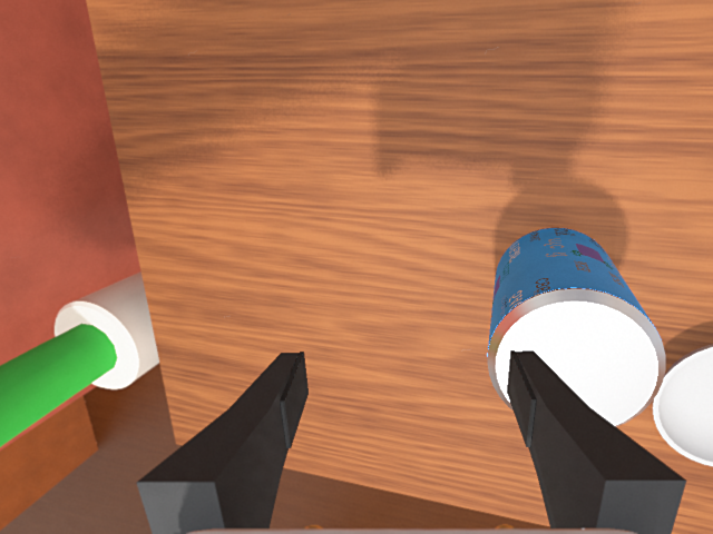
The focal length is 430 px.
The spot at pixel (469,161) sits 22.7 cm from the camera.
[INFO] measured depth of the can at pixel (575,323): 14.5 cm
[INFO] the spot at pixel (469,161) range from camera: 22.7 cm
